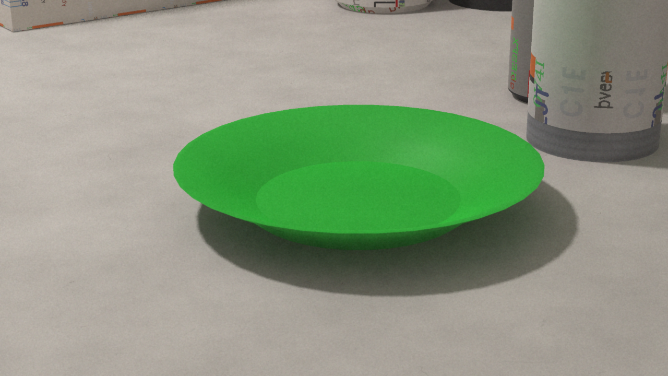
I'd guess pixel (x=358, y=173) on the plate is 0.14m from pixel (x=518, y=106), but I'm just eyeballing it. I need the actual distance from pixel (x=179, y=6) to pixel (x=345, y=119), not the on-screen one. 0.369m
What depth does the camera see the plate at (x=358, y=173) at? 0.515m
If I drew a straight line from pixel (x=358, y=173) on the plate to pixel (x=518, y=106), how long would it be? 0.149m
